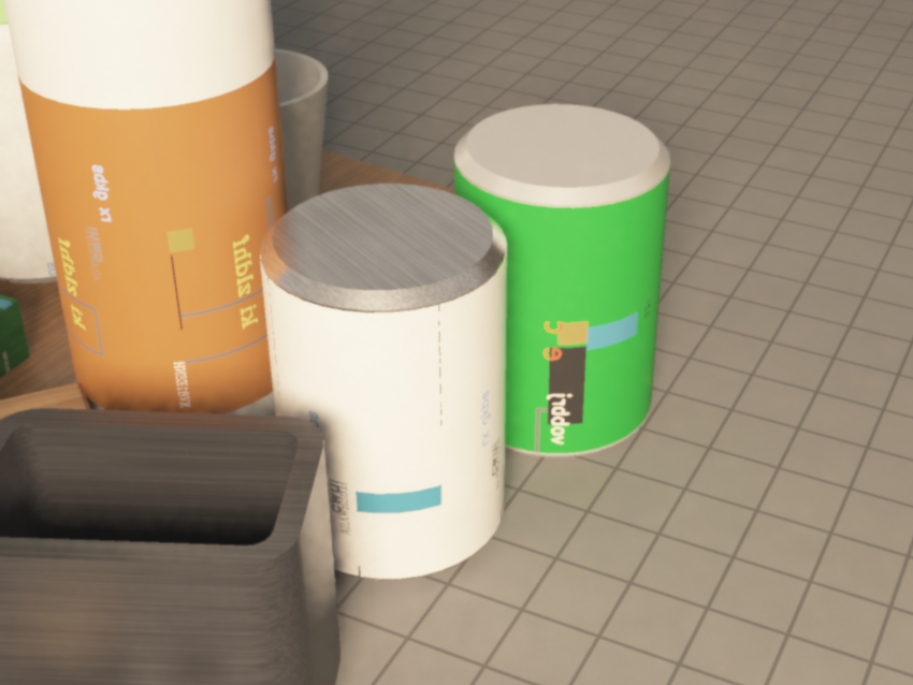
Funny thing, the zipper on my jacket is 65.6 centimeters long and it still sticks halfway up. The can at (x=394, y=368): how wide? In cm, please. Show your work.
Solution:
Depth: about 42.5 cm
Opposite edges: (273, 382), (505, 382)
Size in the image = 505 - 273 = 232 px
Focal length: about 1380 px
Real size = depth * size in the image / focal length = 42.5 * 232 / 1380 = 7.1 cm
